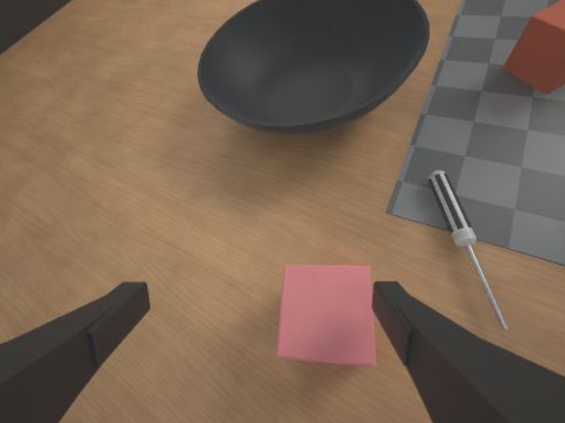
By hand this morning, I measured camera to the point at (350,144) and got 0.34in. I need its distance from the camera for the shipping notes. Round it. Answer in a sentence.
It looks closer to 9in, so I'd double-check that 0.34in.
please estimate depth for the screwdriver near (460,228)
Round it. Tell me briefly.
Roughly 6in.
